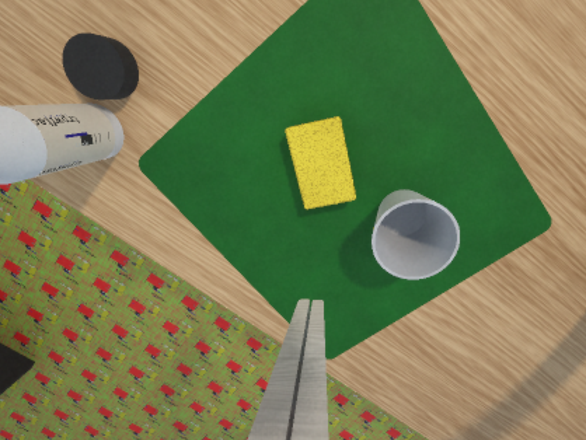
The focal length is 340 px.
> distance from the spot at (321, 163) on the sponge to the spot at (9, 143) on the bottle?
About 24.9 cm.
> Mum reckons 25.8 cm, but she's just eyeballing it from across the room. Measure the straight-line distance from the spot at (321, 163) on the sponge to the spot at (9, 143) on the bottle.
About 24.9 cm.
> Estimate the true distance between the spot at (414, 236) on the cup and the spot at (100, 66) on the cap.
About 36.8 cm.
